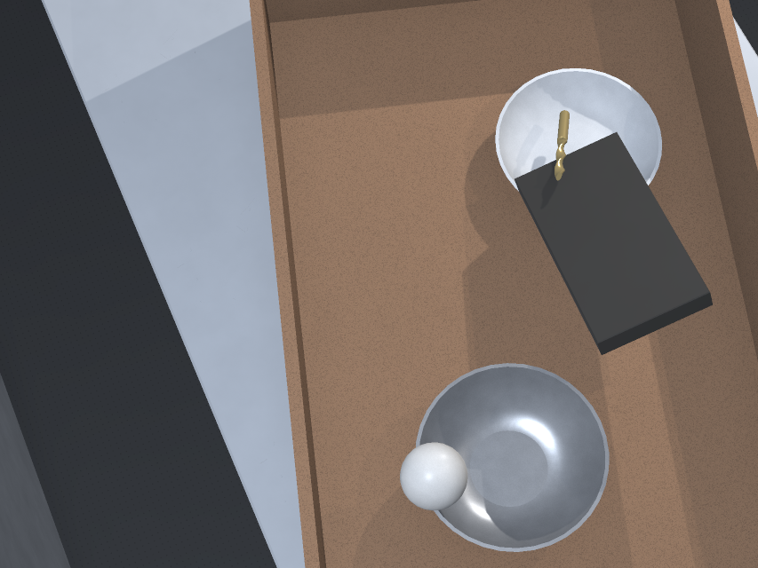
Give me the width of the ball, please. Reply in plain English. The ball measures 5cm across.
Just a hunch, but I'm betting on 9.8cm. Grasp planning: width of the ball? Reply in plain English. The width across the ball works out to 5cm.
